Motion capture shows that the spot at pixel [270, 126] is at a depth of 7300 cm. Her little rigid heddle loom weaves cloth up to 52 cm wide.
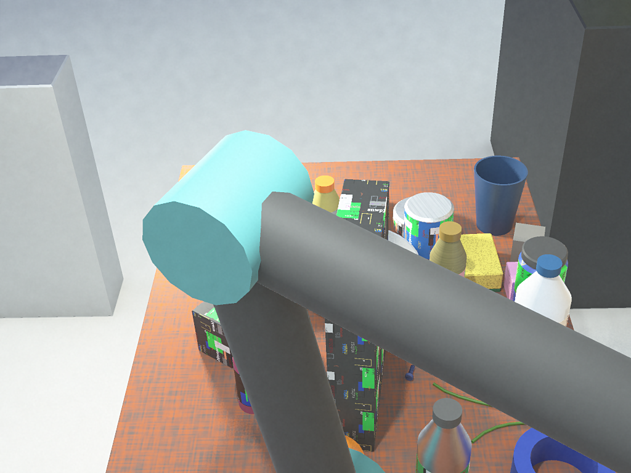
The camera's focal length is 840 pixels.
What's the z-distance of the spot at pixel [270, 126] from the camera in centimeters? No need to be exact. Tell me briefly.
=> It looks closer to 306 cm, so I'd double-check that 7300 cm.
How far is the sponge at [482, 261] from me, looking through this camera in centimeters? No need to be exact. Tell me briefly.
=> Depth: 127 cm.
